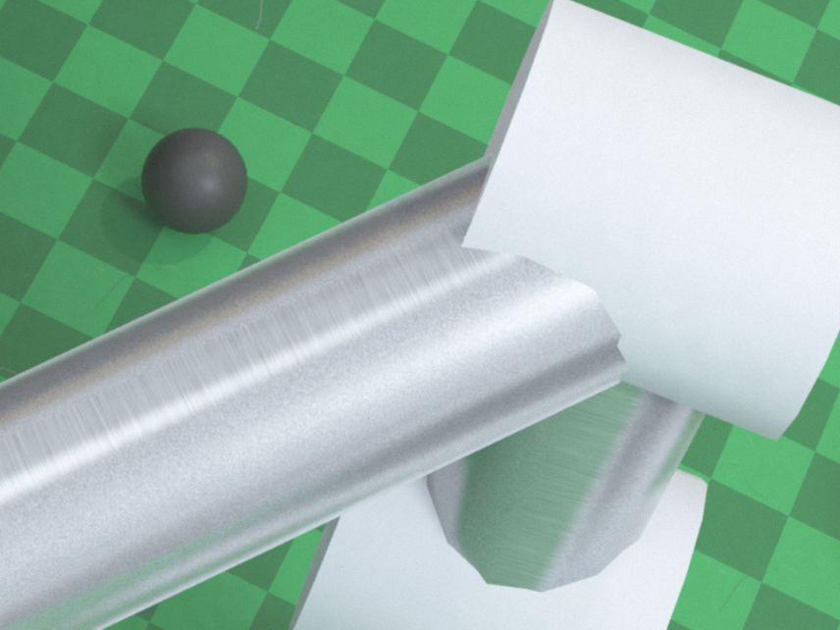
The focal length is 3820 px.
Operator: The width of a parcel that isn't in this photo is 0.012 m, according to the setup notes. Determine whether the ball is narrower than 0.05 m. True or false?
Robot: True.
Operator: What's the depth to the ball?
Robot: The z-distance from the camera to the ball is 1.22 m.
